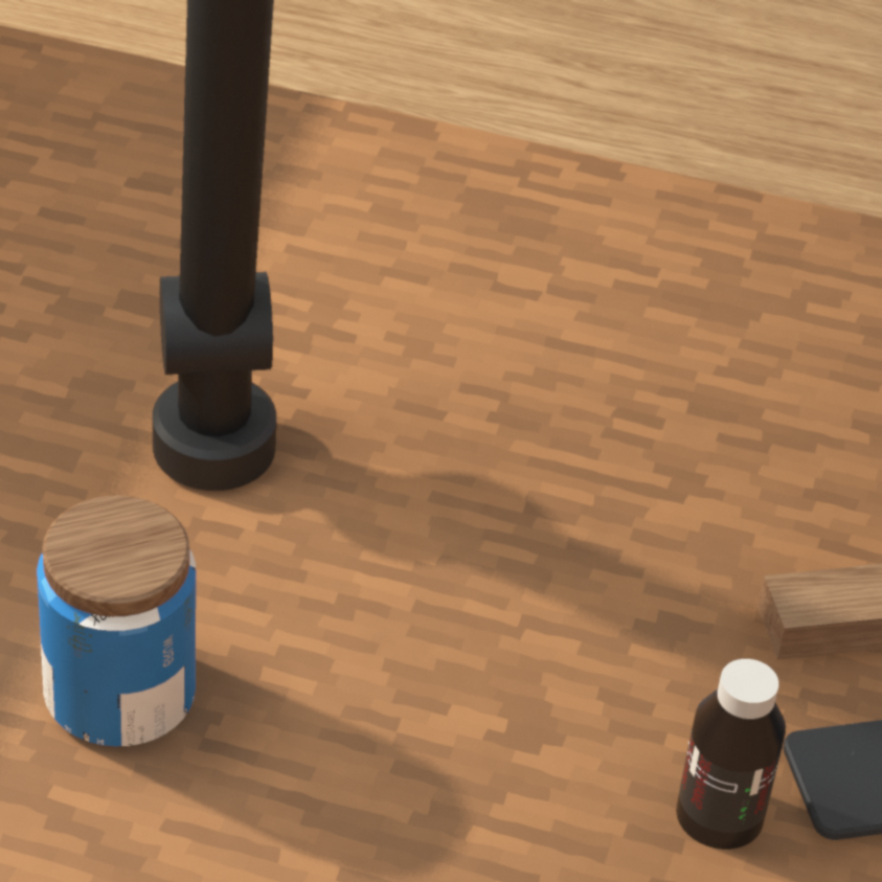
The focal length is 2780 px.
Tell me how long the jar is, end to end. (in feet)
approx. 0.5 ft
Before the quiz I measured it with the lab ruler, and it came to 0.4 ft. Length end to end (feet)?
0.4 ft
